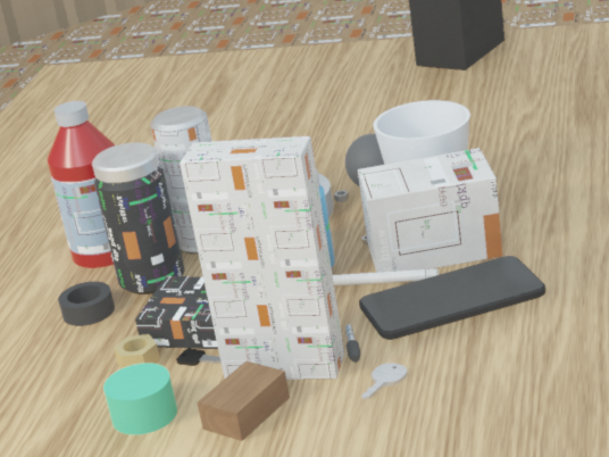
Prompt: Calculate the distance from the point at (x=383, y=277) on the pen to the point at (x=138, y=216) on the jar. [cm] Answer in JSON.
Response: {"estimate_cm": 22.4}

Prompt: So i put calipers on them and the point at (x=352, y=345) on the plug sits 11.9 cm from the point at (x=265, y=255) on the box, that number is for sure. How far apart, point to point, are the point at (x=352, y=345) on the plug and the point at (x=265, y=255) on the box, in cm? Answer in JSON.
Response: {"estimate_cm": 11.9}

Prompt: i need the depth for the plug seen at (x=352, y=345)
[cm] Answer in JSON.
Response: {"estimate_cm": 112.7}

